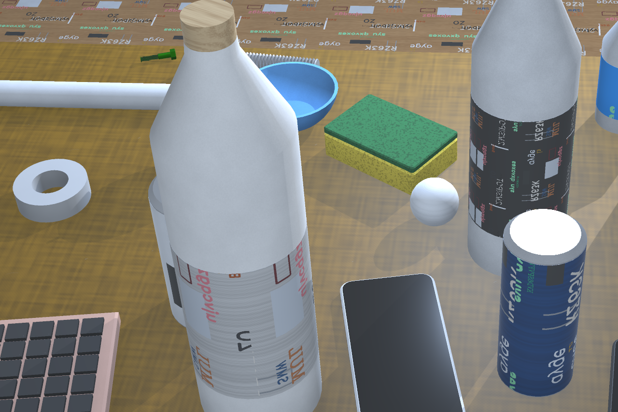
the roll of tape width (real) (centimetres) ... 6
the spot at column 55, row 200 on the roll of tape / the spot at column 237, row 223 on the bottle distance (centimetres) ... 36
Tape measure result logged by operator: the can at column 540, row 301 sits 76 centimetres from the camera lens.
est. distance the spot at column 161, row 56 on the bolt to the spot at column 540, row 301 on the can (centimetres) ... 56
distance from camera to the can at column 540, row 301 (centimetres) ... 76
